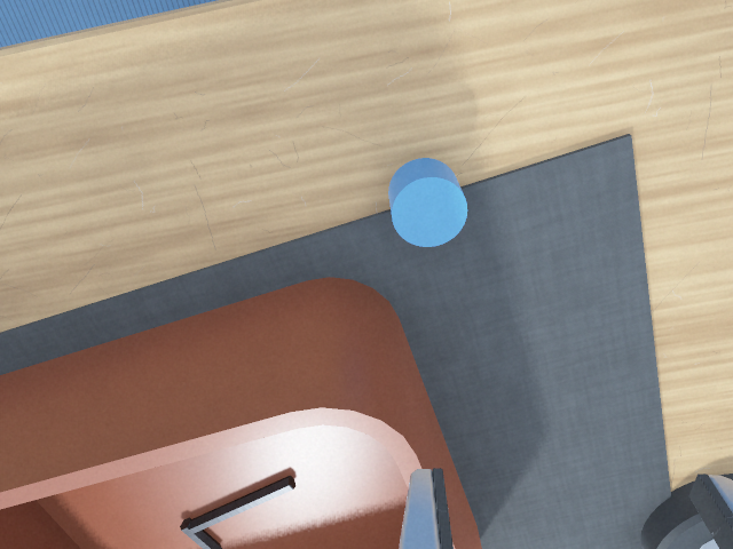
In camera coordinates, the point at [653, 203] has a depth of 26.2 centimetres.
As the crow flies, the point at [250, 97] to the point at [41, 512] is 27.3 centimetres.
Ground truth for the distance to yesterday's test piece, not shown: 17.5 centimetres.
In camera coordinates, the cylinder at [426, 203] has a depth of 23.2 centimetres.
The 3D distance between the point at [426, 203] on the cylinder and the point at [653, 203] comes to 10.8 centimetres.
